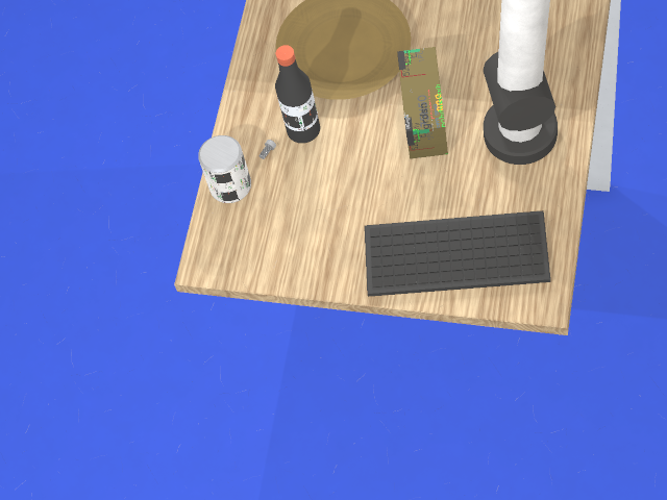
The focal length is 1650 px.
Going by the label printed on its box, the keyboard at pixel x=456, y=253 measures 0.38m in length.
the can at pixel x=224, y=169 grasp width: 0.09m
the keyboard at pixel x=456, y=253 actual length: 0.38m
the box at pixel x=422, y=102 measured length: 0.24m
